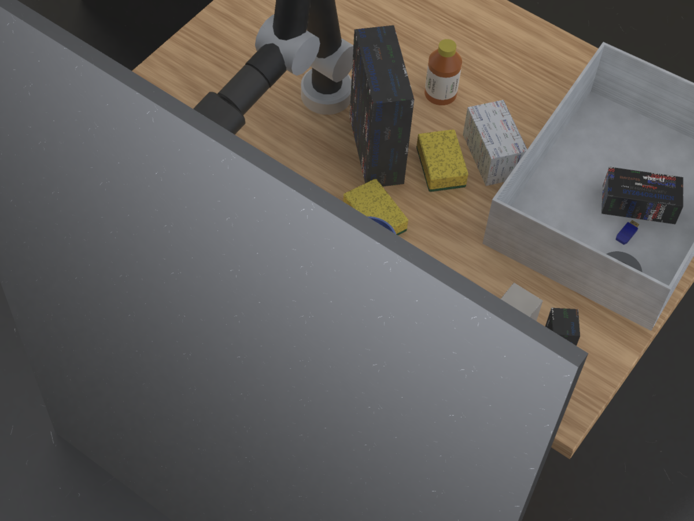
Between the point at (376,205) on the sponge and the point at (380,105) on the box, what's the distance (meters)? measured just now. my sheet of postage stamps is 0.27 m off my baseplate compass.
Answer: As the crow flies, the point at (376,205) on the sponge to the point at (380,105) on the box is 0.19 m.
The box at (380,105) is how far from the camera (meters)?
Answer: Measured from the camera, the box at (380,105) is 1.89 m away.
